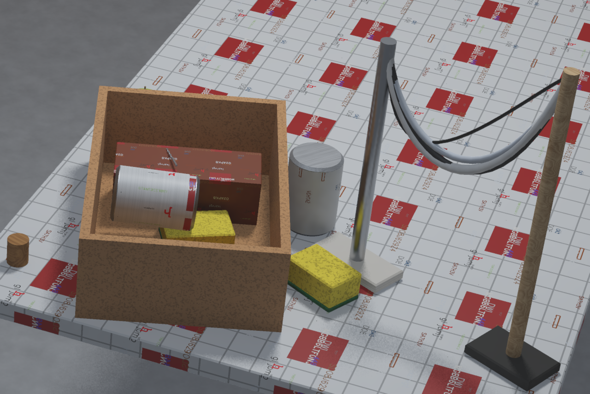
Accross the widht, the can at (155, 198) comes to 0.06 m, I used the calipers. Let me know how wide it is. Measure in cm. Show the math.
True span = 6.0 cm, as given
So the width is 6.0 cm.
